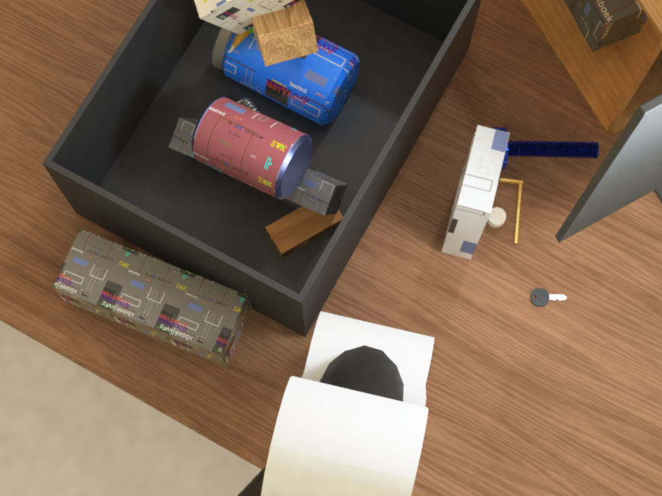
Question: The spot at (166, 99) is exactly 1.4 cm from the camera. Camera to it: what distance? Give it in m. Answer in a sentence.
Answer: I think there's been a mix-up: it looks like 1.4 m, not 1.4 cm.

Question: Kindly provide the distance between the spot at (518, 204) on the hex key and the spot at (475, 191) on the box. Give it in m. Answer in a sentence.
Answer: The distance is about 0.2 m.

